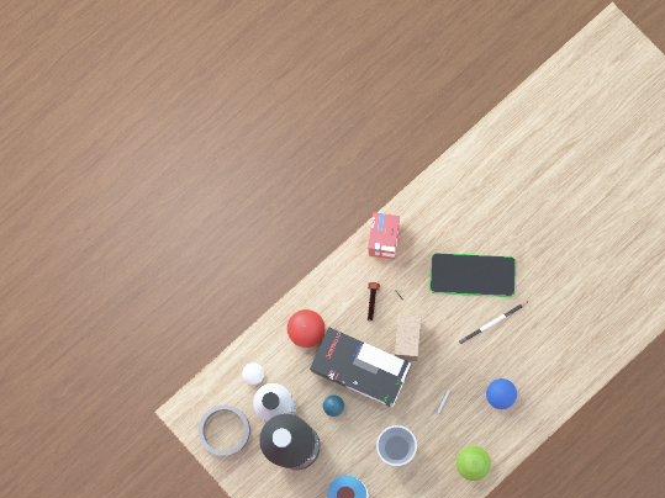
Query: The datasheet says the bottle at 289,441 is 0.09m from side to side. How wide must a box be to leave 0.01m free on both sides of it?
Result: 0.11m
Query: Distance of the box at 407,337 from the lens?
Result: 2.57m
